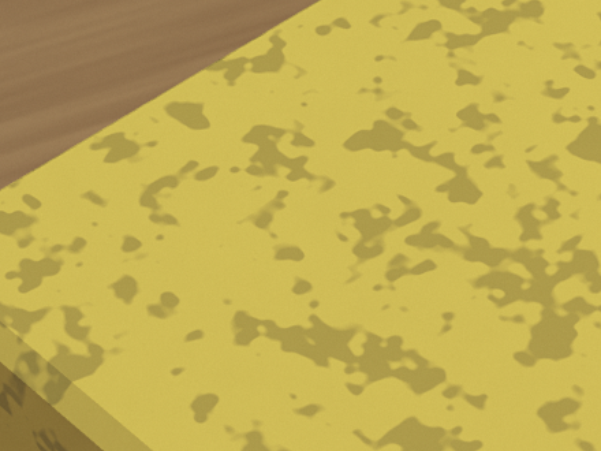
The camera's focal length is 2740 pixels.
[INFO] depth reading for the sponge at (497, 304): 24.3 cm
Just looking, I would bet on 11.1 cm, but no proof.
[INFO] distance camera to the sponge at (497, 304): 24.3 cm
